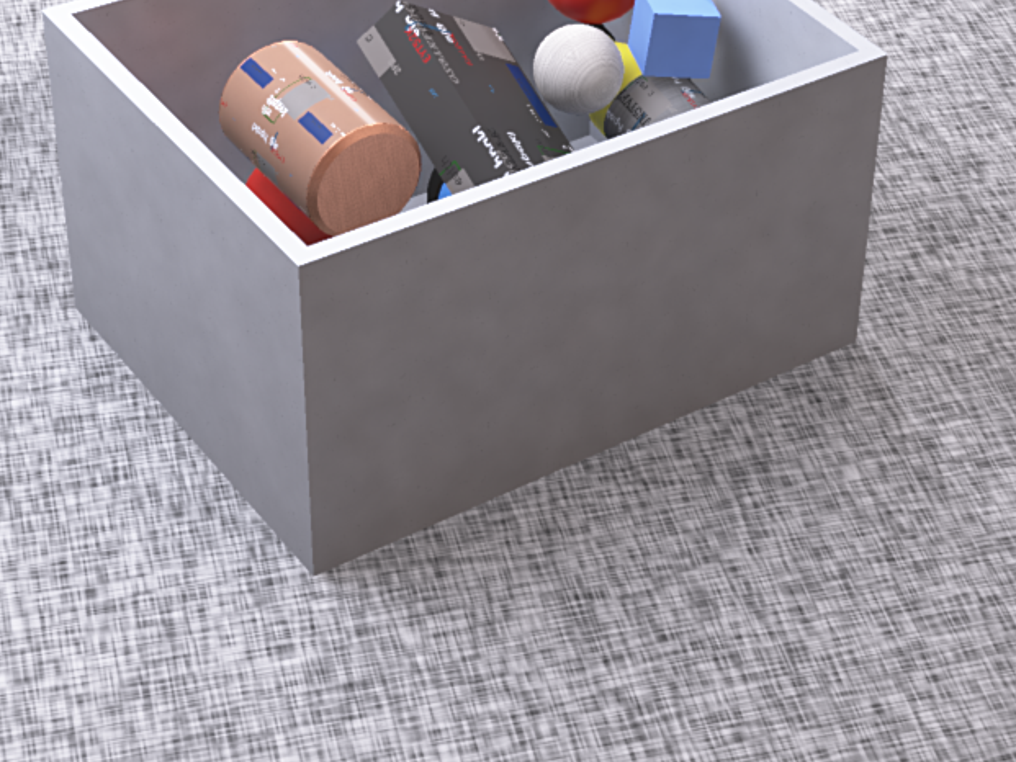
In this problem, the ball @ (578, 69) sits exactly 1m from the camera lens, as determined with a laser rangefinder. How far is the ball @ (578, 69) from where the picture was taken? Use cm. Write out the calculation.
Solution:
Distance = 100.0 cm (given)
There's nothing to calculate: the depth is 100.0 cm.
